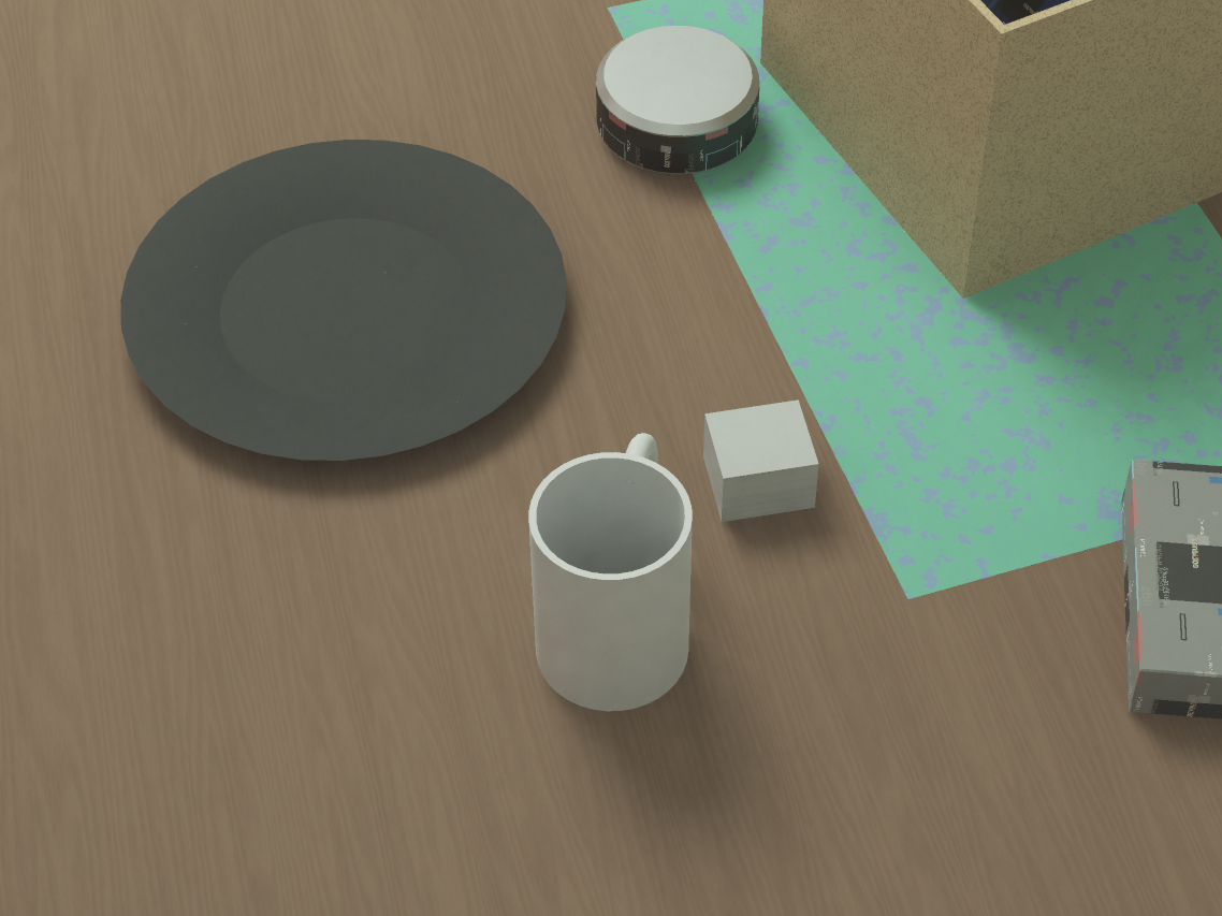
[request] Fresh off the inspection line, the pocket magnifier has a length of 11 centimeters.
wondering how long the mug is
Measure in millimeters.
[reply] 113 mm
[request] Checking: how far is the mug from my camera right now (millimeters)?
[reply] 1016 mm
